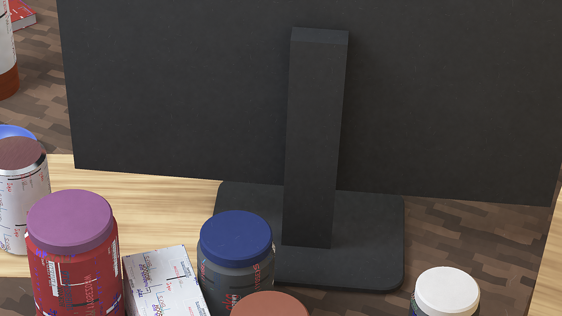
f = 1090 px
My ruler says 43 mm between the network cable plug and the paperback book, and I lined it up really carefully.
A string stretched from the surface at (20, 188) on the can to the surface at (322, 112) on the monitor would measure 326 mm.
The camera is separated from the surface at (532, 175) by 1159 mm.
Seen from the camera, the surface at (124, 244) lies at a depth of 1225 mm.
